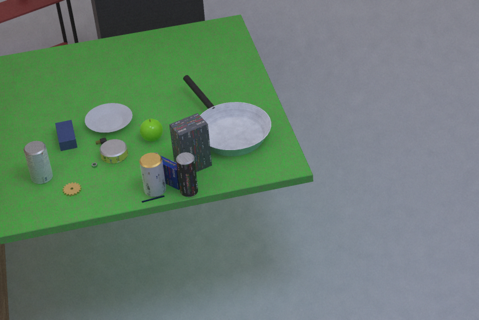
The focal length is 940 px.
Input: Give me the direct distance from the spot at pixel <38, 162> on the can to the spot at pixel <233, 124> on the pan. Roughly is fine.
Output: 0.6 meters
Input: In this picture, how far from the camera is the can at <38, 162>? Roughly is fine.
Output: 2.8 meters
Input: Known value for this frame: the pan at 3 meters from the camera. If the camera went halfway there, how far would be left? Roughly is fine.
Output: 1.5 meters
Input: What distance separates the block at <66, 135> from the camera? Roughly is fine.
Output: 3 meters
